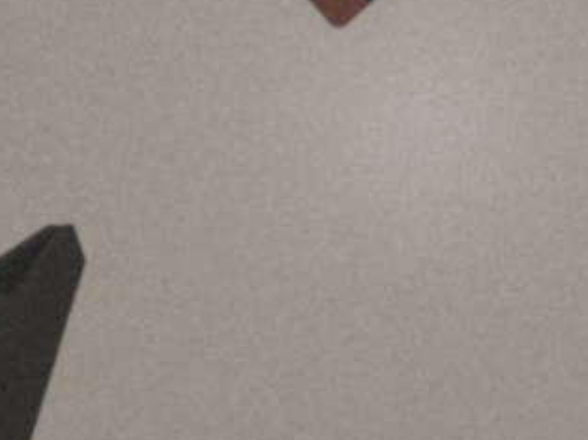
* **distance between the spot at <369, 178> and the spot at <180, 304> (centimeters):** 6.1
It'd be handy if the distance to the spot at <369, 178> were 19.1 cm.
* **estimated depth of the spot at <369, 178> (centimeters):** 19.3
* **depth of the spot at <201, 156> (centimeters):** 20.1
